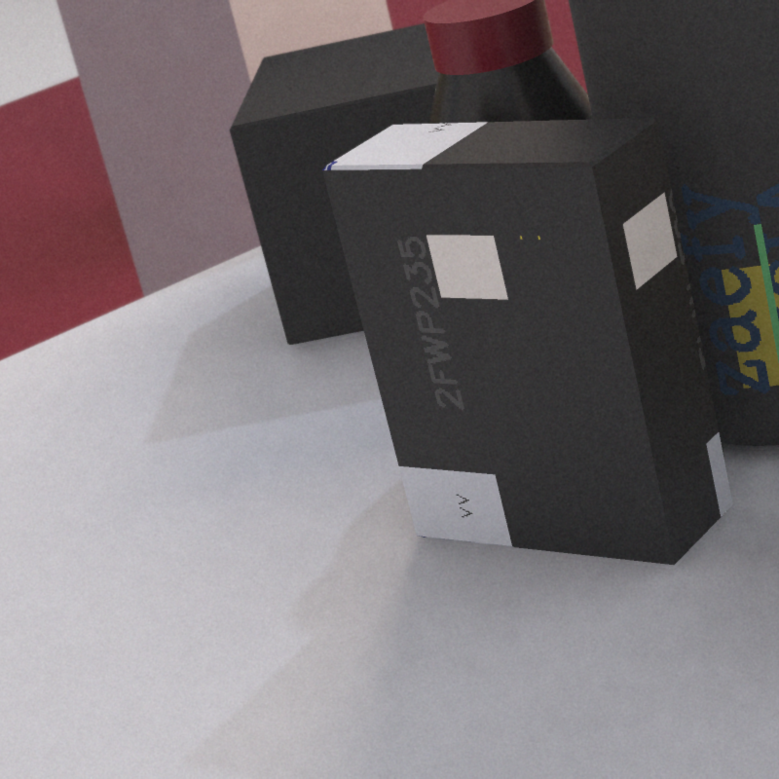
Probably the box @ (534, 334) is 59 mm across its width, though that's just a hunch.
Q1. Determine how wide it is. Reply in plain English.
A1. It measures about 76 mm.

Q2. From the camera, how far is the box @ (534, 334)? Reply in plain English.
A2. The depth is 480 mm.

